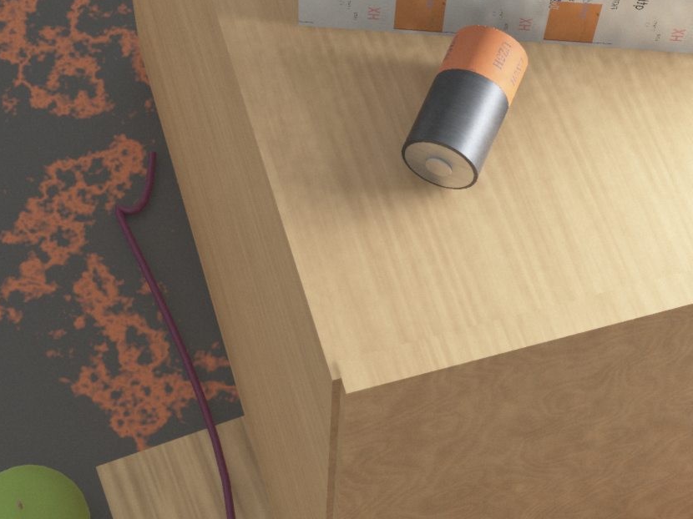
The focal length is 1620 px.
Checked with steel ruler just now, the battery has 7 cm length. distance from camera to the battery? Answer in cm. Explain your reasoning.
True size = 7.0 cm (from the question)
Edge pixels: (430, 183), (500, 31)
Size in pixels = √((500 - 430)² + (183 - 31)²) = 167 px
Depth = focal length · true size / size in pixels = 1620 · 7.0 / 167 = 67.9 cm
